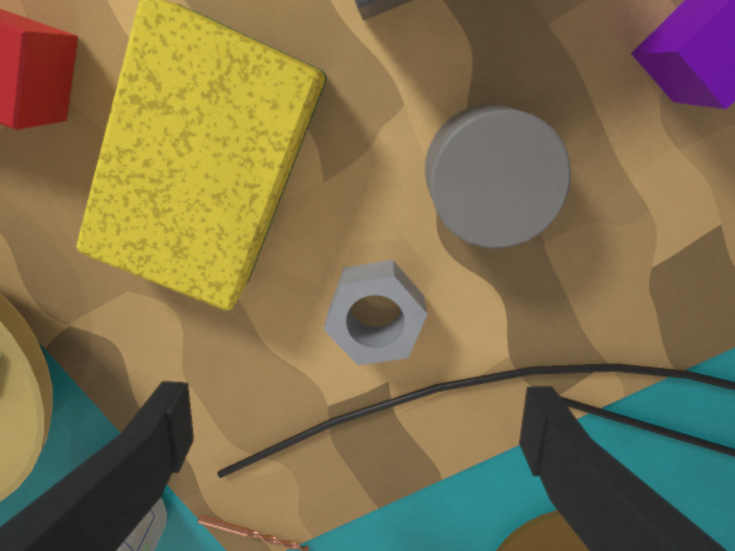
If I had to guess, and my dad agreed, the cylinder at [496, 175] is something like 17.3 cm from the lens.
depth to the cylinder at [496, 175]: 19.7 cm.
